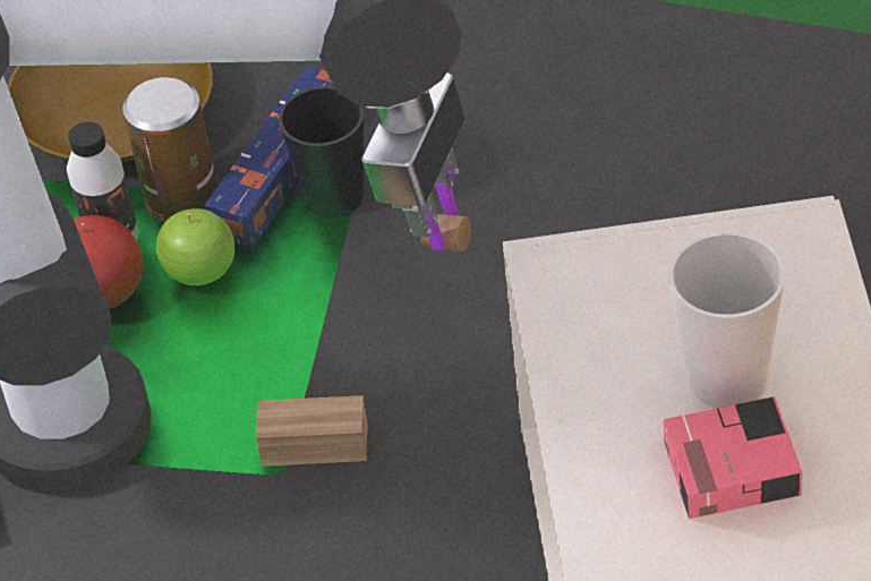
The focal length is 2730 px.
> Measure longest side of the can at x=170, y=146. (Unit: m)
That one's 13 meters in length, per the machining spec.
It looks closer to 0.12 meters, so I'd double-check that 13 meters.
